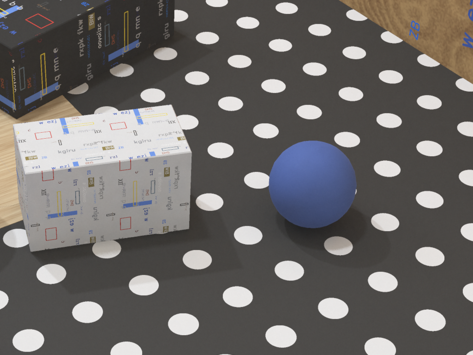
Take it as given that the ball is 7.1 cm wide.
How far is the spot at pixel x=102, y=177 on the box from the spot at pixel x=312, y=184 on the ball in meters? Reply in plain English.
Straight-line distance, the spot at pixel x=102, y=177 on the box to the spot at pixel x=312, y=184 on the ball: 0.169 meters.
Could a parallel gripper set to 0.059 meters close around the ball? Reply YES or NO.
NO
